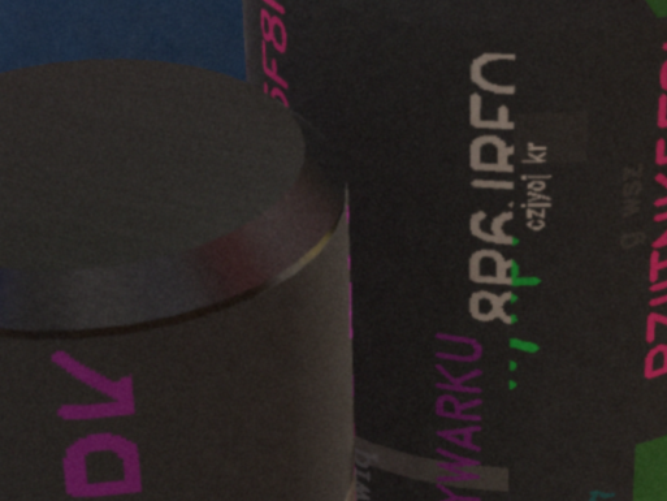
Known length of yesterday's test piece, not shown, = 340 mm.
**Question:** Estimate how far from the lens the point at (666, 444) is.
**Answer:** It's about 290 mm away.

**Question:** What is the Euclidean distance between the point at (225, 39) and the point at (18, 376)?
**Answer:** Close to 224 mm.

